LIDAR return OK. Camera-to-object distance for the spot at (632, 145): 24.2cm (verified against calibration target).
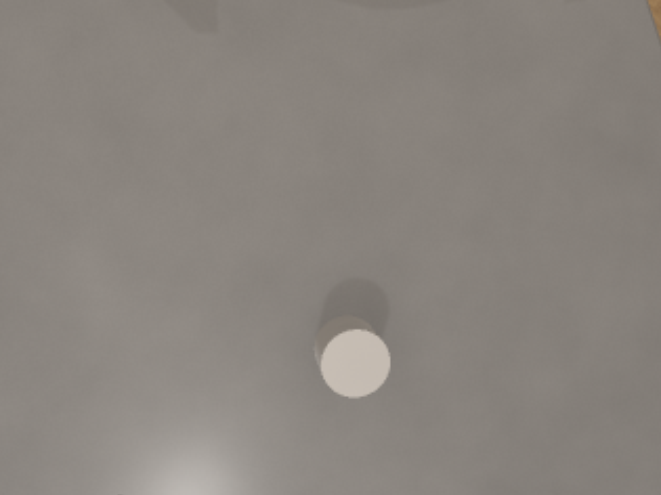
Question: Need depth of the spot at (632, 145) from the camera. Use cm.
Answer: 24.2

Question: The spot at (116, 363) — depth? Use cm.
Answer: 22.9

